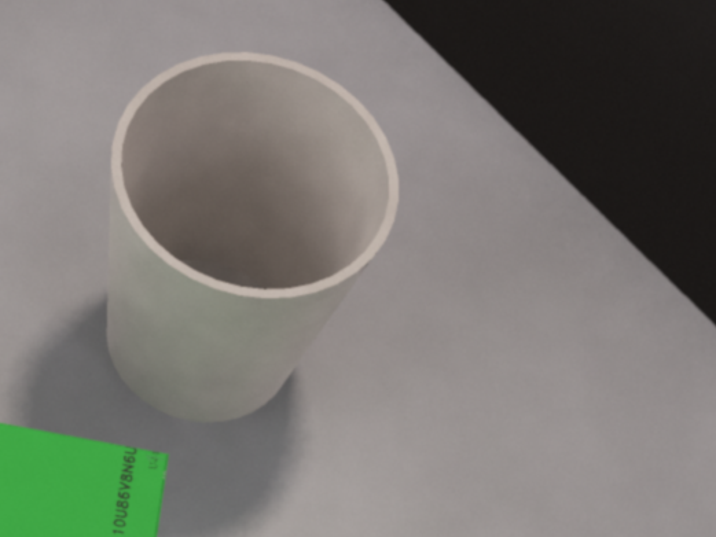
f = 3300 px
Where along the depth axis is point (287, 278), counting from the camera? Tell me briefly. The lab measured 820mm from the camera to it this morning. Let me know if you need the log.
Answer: 820mm from the camera.
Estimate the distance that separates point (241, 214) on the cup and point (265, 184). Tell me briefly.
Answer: I get 14mm.
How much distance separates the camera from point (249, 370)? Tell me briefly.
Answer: The depth is 781mm.
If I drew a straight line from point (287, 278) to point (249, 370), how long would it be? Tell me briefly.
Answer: I get 45mm.
